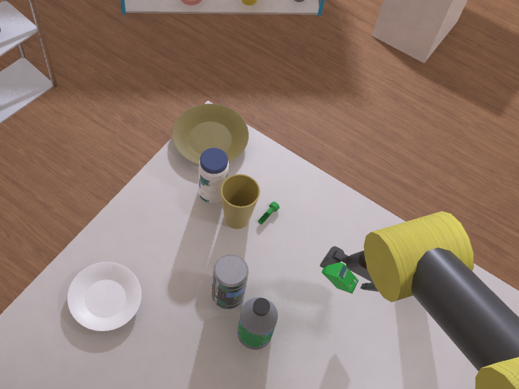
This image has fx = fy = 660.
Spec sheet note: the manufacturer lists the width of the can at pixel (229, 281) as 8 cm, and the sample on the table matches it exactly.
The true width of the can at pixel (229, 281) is 8 cm.
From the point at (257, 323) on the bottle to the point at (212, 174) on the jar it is 42.5 cm.
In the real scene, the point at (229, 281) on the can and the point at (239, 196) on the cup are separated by 32 cm, point to point.
